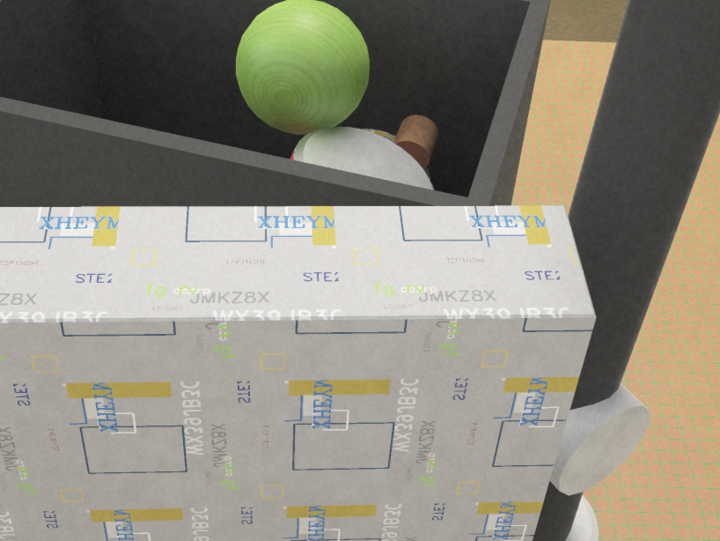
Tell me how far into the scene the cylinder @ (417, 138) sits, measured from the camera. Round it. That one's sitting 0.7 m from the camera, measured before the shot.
Measured from the camera, the cylinder @ (417, 138) is 0.7 m away.

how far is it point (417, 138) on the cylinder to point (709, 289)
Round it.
Between point (417, 138) on the cylinder and point (709, 289), the distance is 0.22 m.

